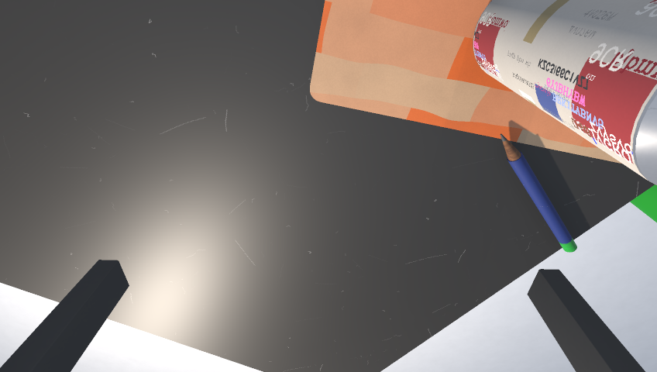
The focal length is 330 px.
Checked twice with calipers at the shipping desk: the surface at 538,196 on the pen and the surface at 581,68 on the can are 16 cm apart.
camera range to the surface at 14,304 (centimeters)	137.6
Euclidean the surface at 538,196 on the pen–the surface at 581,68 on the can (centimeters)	16
